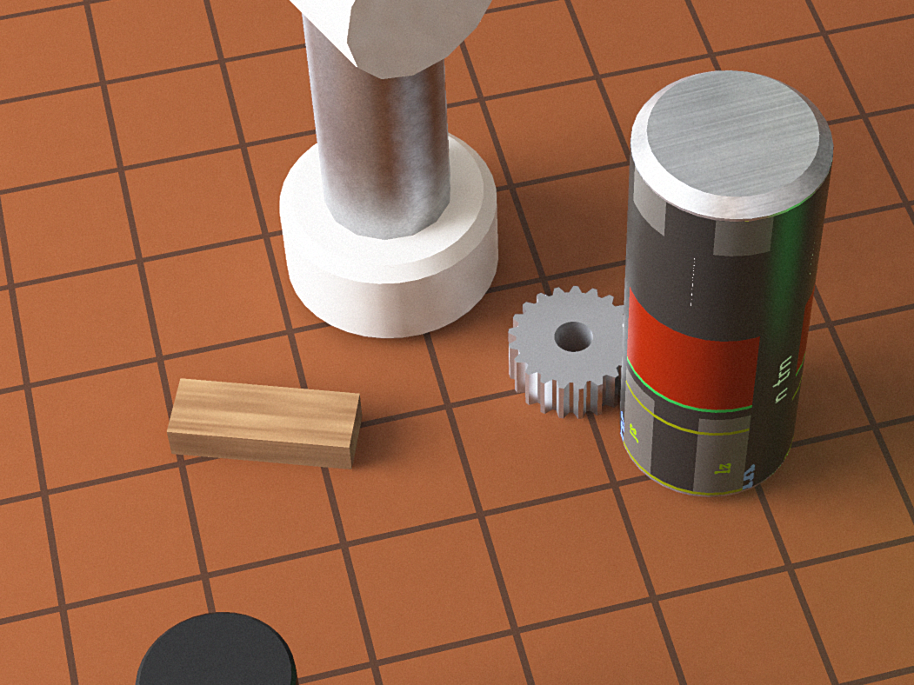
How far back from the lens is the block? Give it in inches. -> 27.2
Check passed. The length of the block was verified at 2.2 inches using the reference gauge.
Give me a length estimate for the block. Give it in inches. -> 2.2
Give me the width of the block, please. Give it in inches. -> 0.9
